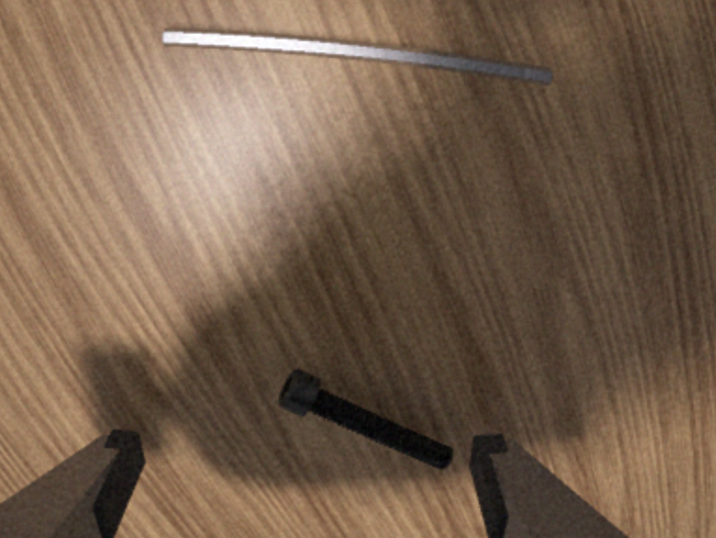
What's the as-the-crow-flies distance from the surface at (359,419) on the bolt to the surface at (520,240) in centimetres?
5 centimetres
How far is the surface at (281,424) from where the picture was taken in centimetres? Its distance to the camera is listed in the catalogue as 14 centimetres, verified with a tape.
14 centimetres
